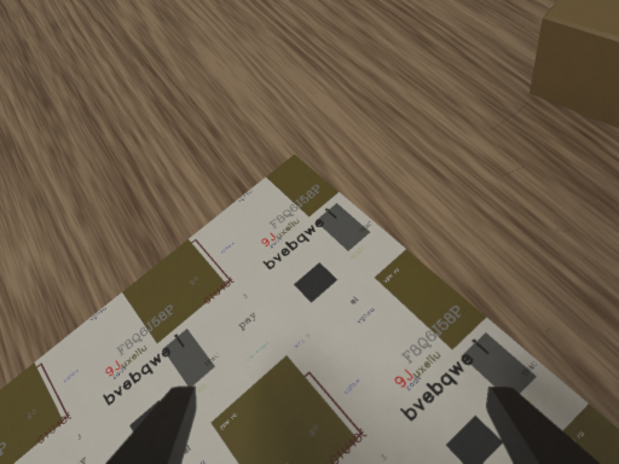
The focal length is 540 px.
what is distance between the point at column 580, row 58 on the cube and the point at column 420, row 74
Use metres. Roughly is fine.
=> Estimated: 0.06 meters.
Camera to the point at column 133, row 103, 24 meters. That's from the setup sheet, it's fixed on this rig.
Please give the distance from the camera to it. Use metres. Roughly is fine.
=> That 24 meters doesn't fit this picture. I'd estimate 0.24 meters.
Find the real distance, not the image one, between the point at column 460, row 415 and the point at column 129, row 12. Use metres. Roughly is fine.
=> It comes to 0.25 meters.
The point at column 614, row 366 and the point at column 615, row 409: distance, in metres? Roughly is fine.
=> Straight line: 0.01 meters.
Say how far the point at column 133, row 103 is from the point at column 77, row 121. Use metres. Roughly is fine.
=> Looks like 0.03 meters.
